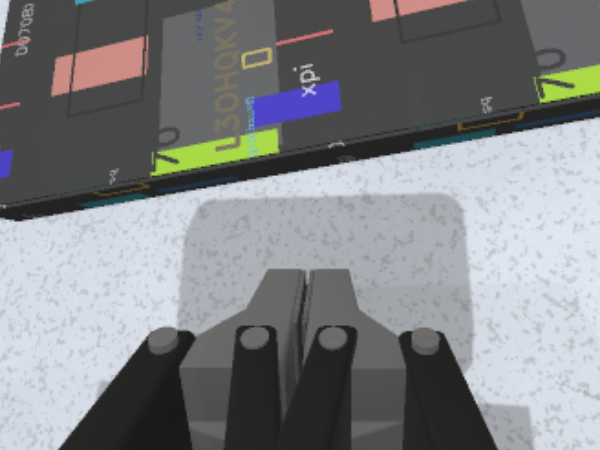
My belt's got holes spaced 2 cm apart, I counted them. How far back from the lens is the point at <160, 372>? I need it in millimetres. Estimated at 80 mm.
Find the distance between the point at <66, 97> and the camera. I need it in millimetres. It's 149 mm away.
